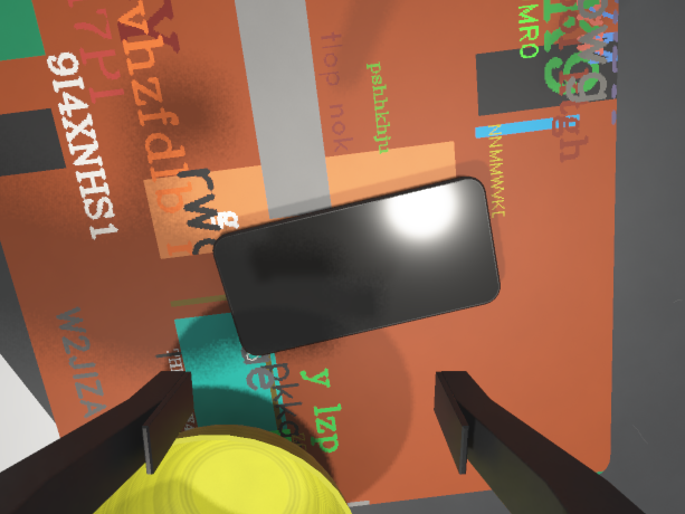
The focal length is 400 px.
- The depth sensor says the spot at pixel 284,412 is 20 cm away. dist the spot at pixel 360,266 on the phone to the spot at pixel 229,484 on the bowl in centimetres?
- Around 13.3 cm.
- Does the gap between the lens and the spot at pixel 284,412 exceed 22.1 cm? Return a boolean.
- False
